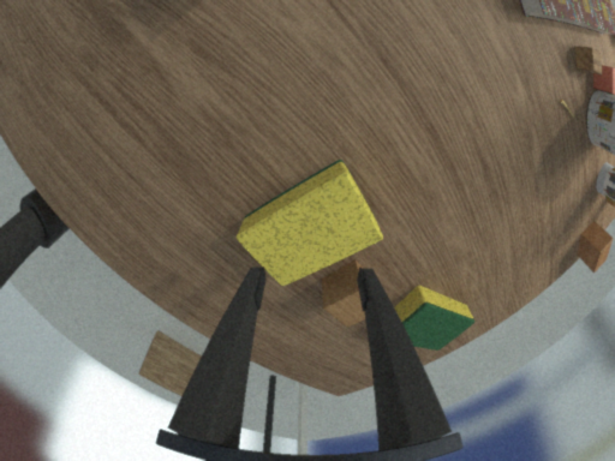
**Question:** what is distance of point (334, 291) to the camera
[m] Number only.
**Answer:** 0.22

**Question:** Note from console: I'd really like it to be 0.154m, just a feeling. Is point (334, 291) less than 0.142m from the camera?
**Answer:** No

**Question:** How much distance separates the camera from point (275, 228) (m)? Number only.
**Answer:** 0.174

